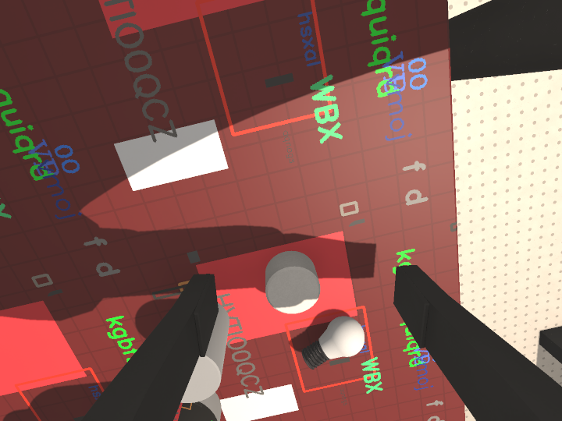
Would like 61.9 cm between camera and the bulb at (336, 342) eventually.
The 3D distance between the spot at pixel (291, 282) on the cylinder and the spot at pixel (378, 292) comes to 6.7 cm.
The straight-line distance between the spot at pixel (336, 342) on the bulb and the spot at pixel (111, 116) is 17.7 cm.
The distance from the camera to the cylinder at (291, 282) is 17.2 cm.
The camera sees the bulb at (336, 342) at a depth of 18.9 cm.
